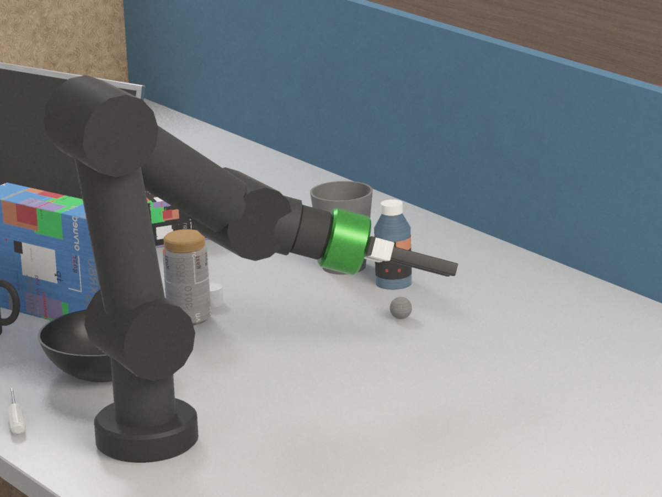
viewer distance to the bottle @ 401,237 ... 3.14m
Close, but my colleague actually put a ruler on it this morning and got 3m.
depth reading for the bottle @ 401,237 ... 3m
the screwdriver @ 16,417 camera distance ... 2.64m
